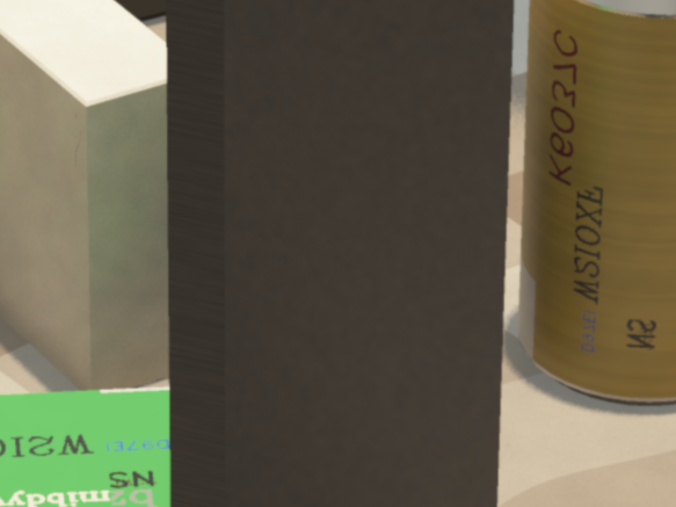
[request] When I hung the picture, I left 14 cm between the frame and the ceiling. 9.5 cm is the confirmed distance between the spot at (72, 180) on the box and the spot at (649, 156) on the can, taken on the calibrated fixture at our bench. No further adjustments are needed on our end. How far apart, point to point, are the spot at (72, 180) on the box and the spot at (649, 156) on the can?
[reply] 9.5 cm
